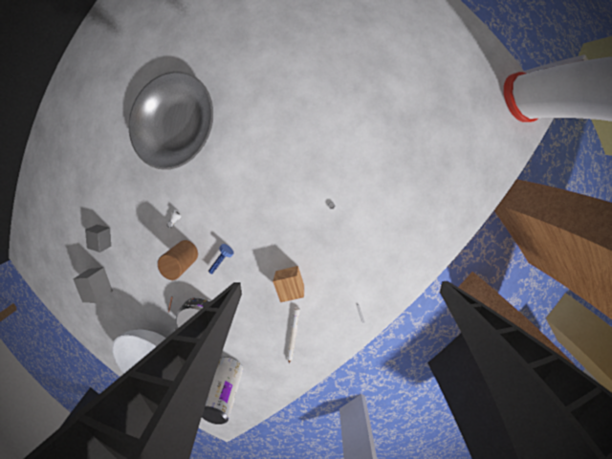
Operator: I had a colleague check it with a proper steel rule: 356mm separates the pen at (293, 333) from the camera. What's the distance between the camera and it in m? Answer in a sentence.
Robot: The camera sees the pen at (293, 333) at a depth of 0.356 metres.
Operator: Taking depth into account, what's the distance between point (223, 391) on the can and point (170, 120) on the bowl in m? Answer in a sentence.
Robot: The Euclidean distance from point (223, 391) on the can to point (170, 120) on the bowl measures 0.365 metres.
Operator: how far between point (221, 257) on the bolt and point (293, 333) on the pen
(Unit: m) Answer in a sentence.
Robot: Going straight from point (221, 257) on the bolt to point (293, 333) on the pen covers 0.145 metres.
